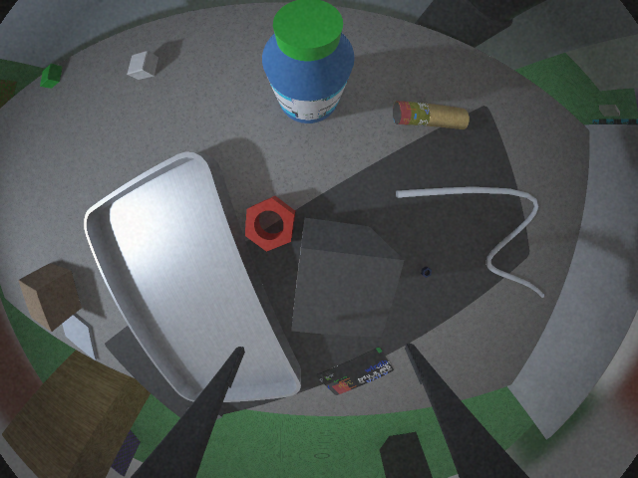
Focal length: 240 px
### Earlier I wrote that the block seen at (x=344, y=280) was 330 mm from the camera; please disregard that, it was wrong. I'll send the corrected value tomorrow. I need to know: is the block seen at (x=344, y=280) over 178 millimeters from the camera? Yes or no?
No.

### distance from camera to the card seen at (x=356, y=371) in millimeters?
Roughly 262 millimeters.

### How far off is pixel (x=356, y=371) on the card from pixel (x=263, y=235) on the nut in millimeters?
Roughly 202 millimeters.

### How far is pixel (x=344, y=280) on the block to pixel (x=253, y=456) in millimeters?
Roughly 2647 millimeters.

